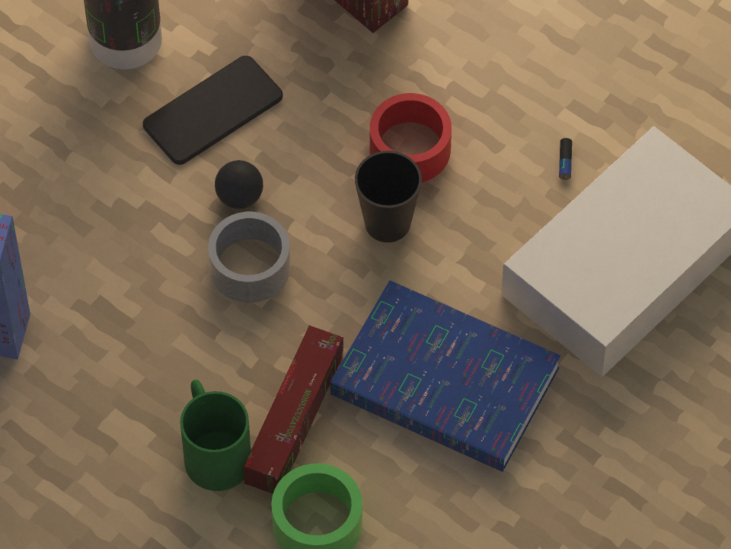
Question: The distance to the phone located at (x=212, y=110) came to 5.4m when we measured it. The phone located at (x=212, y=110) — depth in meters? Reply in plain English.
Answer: The phone located at (x=212, y=110) is at a depth of 5.4m.

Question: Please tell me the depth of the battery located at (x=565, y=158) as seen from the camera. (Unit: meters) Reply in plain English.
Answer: The z-distance from the camera to the battery located at (x=565, y=158) is 5.34m.

